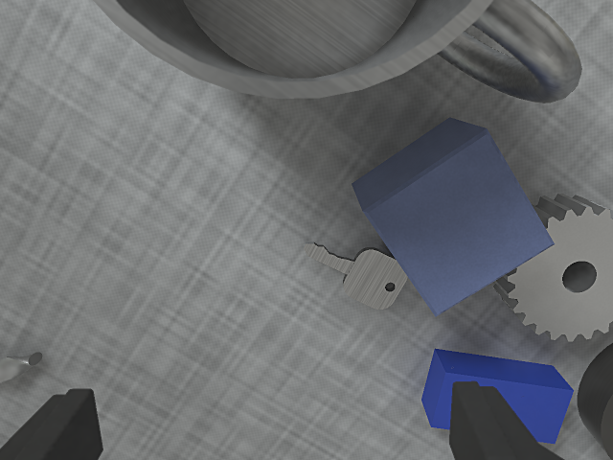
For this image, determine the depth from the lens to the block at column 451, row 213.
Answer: around 155 mm
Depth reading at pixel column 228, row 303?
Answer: around 210 mm
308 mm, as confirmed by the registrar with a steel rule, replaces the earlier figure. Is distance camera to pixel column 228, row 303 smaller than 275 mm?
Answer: no
